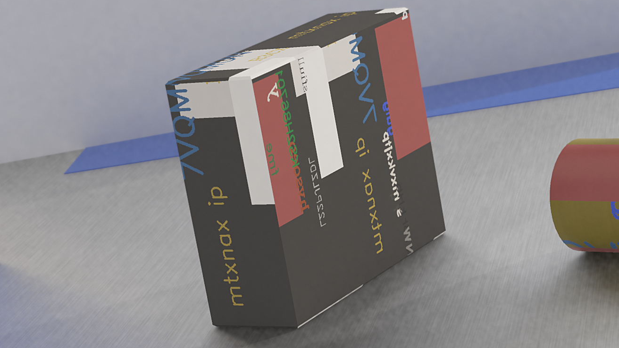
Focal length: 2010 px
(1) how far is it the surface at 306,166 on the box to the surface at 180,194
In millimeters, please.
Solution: 192 mm
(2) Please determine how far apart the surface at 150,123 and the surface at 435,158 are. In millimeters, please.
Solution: 178 mm
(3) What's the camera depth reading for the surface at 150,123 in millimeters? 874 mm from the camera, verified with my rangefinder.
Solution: 874 mm
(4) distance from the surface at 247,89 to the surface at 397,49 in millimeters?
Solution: 78 mm
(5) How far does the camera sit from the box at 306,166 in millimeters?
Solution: 571 mm
